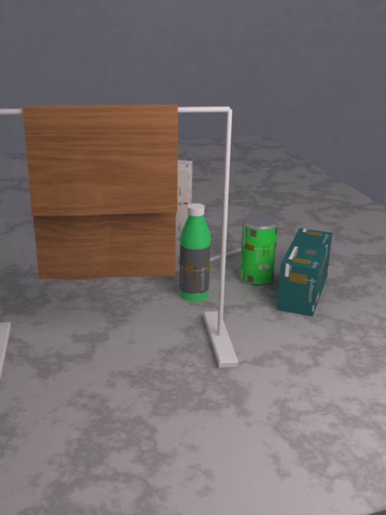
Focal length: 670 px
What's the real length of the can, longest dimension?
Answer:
close to 5.3 in
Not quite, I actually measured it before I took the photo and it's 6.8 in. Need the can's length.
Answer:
It's 6.8 in long.
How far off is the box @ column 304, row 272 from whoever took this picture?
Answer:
The depth is 59.1 in.
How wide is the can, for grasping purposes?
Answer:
3.3 in
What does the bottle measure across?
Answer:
2.7 in wide.
